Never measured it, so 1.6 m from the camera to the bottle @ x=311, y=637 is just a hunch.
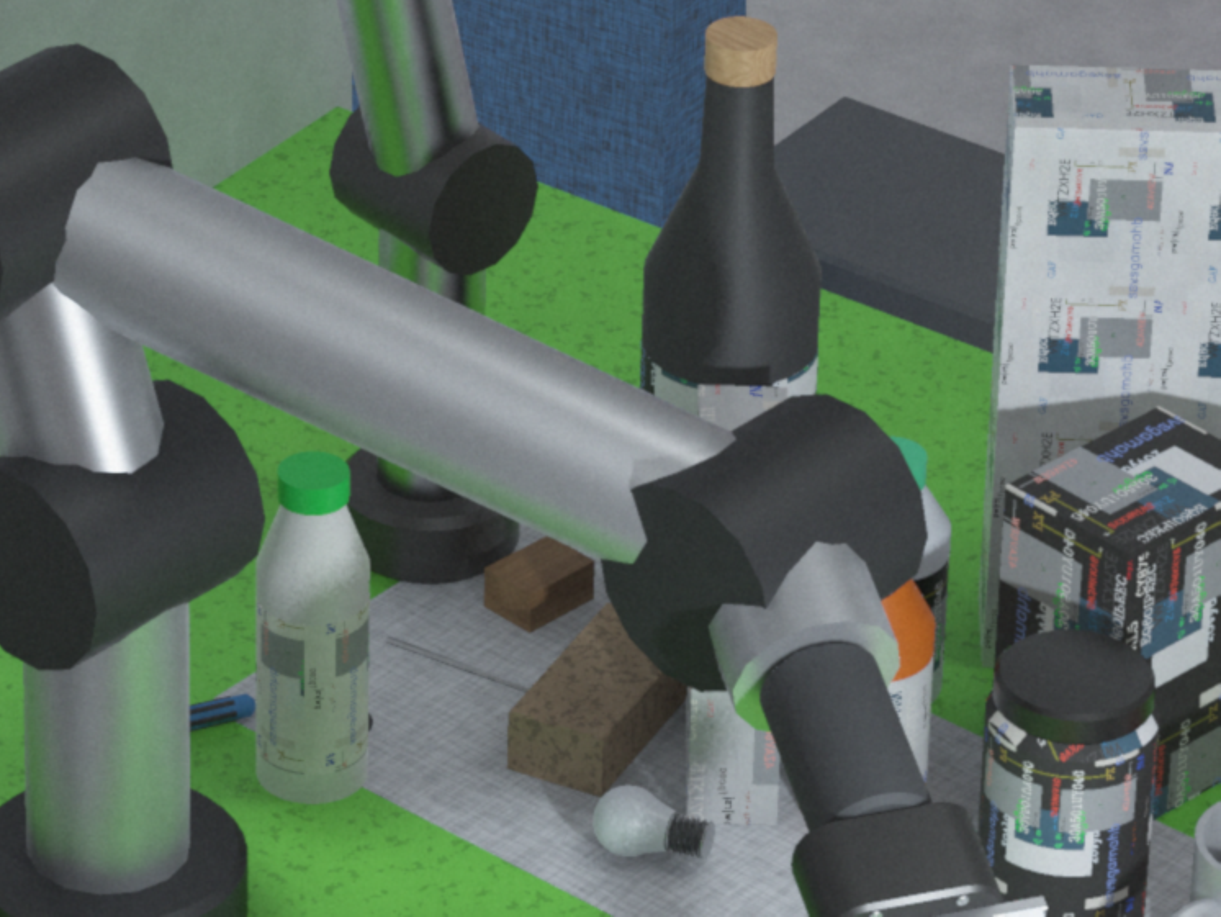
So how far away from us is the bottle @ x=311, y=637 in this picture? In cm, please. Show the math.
True size ≈ 4.7 cm
Endpoints: (256, 627), (369, 627)
Apparent size = 369 − 256 = 113 px
Focal length ≈ 7120 px
Distance = focal length × true size ÷ apparent size = 7120 × 4.7 ÷ 113 = 296.1 cm
